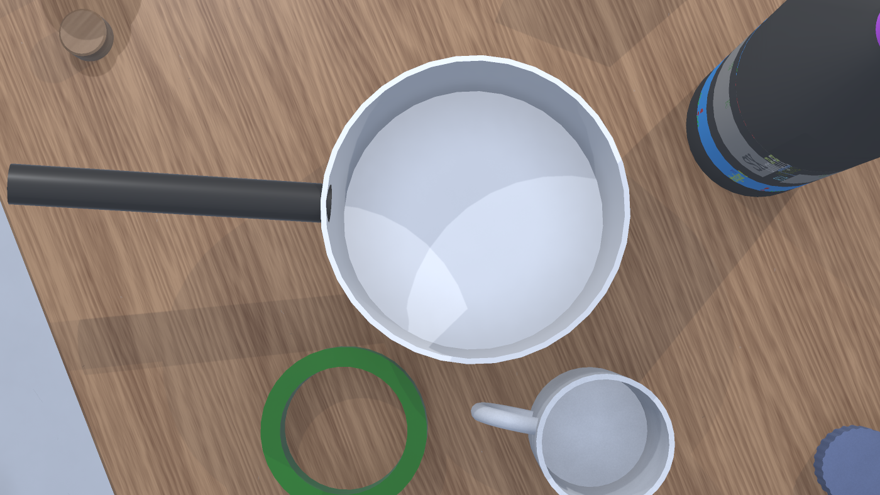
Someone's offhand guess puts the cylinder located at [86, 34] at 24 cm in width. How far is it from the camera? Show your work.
Physical size ≈ 3.3 cm
Opposite edges: (66, 15), (106, 55)
Size in the image = √((106 − 66)² + (55 − 15)²) = 57 px
Focal length ≈ 1400 px
Depth = focal length × physical size / size in the image = 1400 × 3.3 / 57 = 81.1 cm
